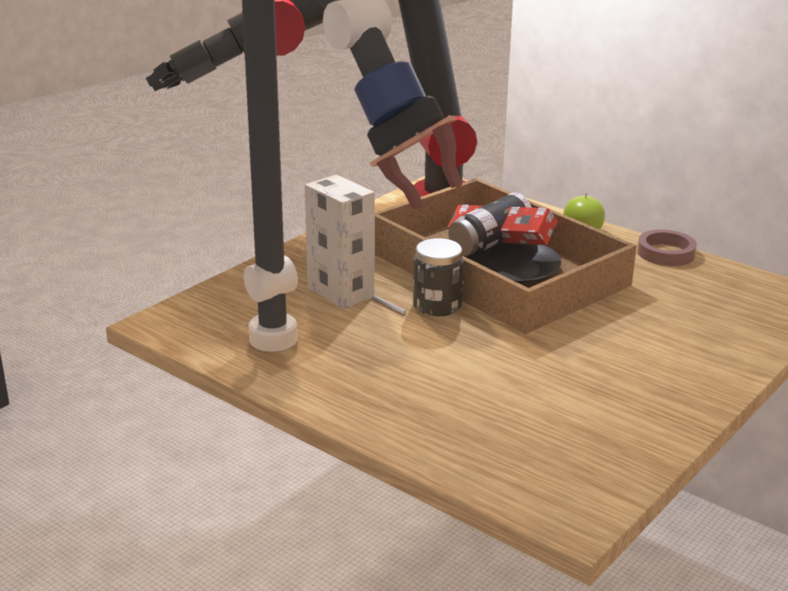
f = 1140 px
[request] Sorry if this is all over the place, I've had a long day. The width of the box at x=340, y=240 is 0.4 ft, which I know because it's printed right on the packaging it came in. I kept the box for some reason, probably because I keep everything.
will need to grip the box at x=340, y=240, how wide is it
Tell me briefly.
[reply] 0.4 ft
